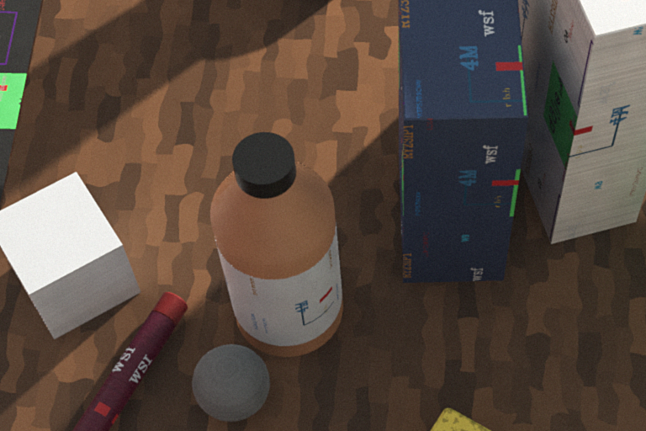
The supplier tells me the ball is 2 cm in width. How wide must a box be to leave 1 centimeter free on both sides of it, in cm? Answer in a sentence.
That would be 4 centimeters.
